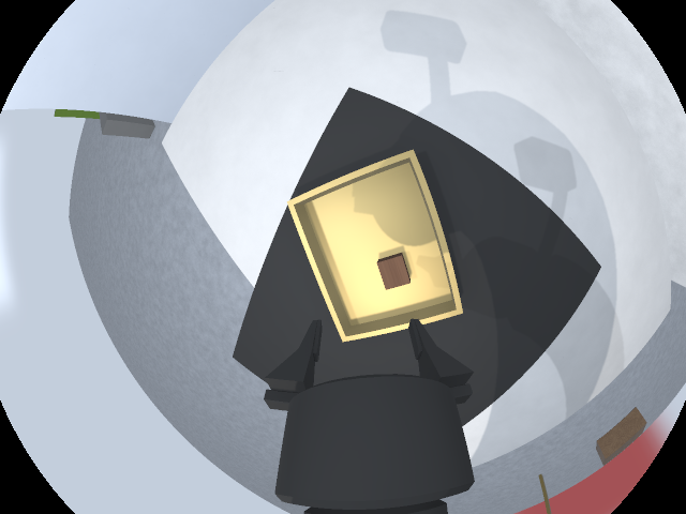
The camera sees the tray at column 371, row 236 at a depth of 23.3 centimetres.
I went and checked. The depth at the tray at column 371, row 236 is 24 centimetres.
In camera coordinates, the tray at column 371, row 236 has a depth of 24 centimetres.
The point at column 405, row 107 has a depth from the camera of 20.2 centimetres.
